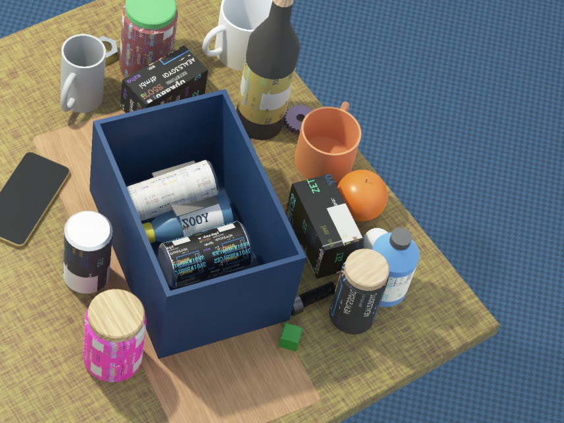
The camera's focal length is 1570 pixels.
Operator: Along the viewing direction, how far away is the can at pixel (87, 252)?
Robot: 2.14 m
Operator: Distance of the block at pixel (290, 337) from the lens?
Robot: 2.21 m
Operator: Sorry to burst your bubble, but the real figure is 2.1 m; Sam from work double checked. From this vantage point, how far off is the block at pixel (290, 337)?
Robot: 2.1 m
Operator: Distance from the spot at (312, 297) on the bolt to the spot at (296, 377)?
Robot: 0.12 m
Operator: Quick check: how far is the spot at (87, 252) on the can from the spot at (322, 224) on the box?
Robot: 0.33 m
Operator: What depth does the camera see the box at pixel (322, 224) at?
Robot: 2.15 m
